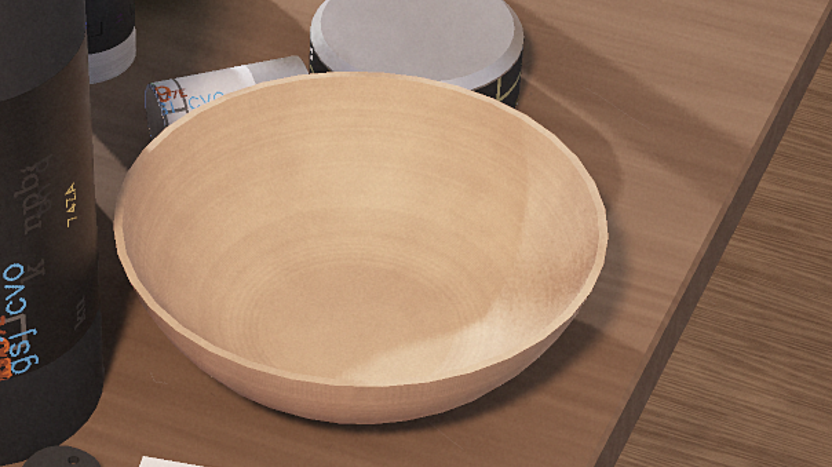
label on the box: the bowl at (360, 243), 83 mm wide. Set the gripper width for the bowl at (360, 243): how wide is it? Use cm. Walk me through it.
Physical size ≈ 8.3 cm (as stated)
No estimate is needed, so the answer is 8.3 cm.
